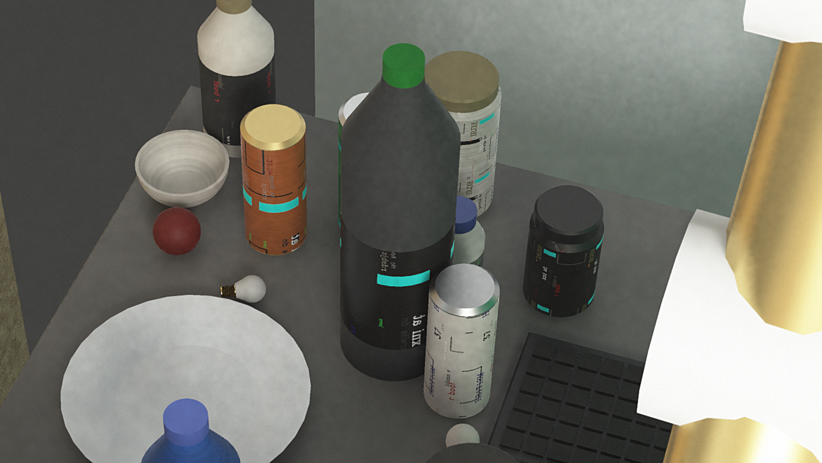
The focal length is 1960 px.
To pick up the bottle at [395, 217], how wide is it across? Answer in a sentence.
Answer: I'd put it at 0.09 m.
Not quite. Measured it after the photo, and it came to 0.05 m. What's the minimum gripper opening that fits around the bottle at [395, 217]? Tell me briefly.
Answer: 0.05 m, going by the figure you gave.
